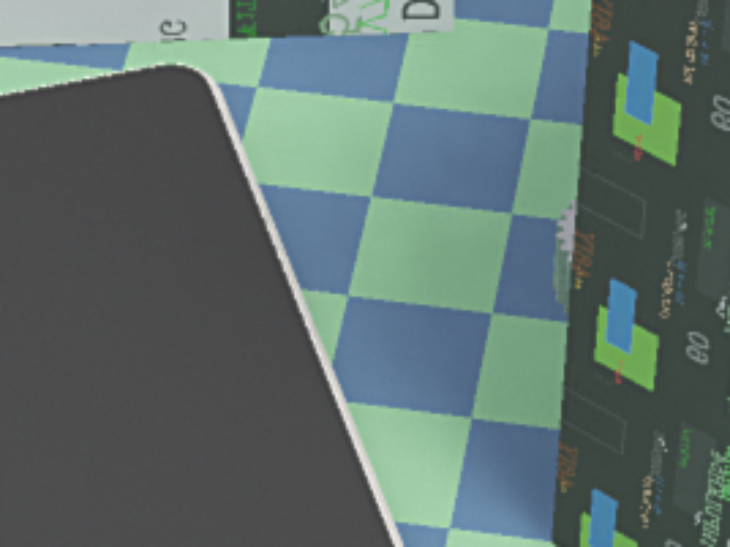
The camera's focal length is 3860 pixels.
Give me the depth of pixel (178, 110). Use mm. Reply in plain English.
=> Measured from the camera, pixel (178, 110) is 816 mm away.
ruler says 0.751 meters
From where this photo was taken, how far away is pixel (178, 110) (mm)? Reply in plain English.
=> Pixel (178, 110) is at a depth of 751 mm.
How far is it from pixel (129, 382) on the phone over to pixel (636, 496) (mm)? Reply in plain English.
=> In the real scene, pixel (129, 382) on the phone and pixel (636, 496) are separated by 99 mm, point to point.
